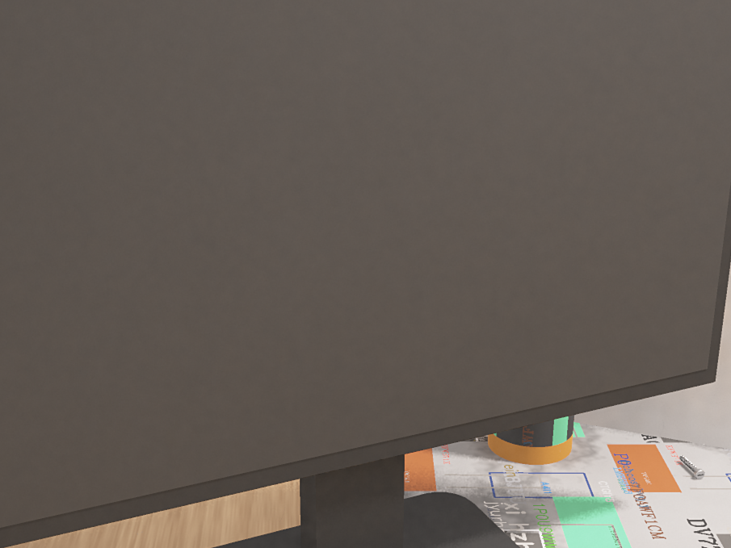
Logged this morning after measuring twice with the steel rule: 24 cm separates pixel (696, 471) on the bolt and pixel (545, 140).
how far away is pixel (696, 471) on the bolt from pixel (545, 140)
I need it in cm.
24 cm
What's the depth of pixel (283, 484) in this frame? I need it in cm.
53.1 cm
